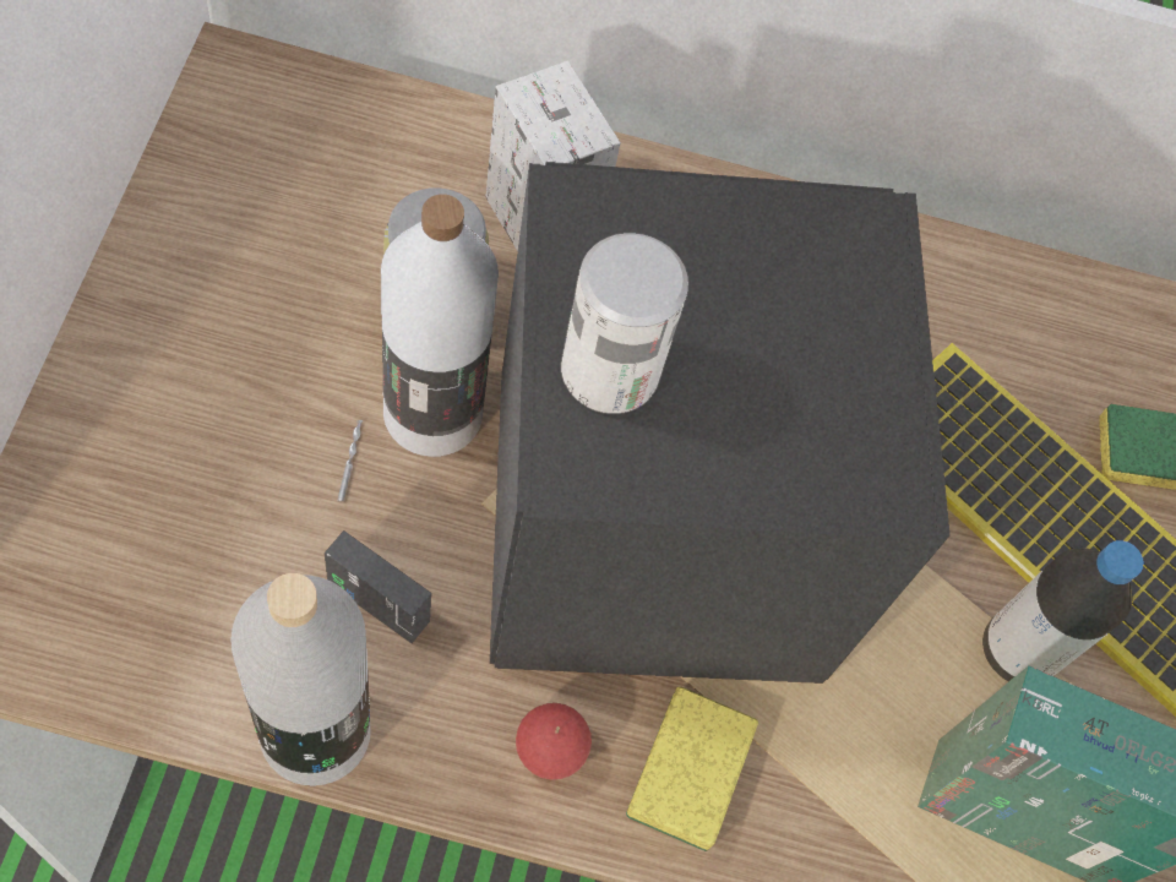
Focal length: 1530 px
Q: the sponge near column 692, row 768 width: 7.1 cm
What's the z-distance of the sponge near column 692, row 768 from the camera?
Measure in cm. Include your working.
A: True size ≈ 7.1 cm (your figure)
Endpoints: (651, 752), (735, 785)
Size in pixels = √((735 − 651)² + (785 − 752)²) = 90 px
Depth = focal length × true size / size in pixels = 1530 × 7.1 / 90 = 120.7 cm
